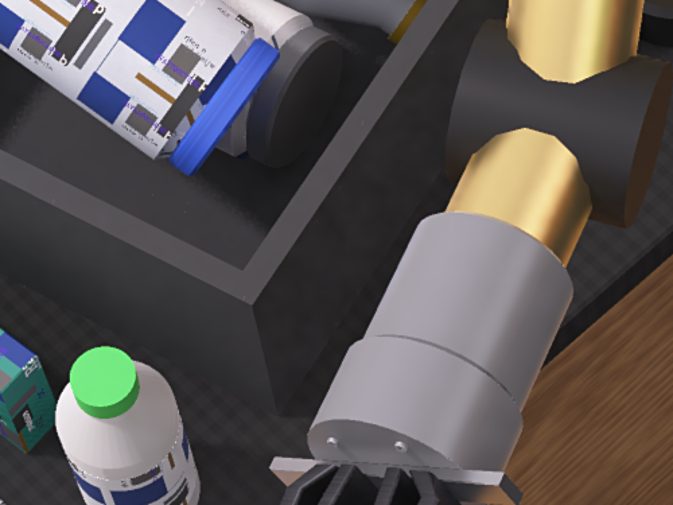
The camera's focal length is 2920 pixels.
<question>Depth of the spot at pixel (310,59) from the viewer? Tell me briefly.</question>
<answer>Somewhere near 1.46 m.</answer>
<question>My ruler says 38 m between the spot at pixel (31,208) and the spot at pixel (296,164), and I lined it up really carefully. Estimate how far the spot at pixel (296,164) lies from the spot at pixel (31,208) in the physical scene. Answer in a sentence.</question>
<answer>38 m can't be right. It looks like about 0.17 m.</answer>
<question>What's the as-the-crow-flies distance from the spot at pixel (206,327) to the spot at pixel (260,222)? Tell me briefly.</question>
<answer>Approximately 0.11 m.</answer>
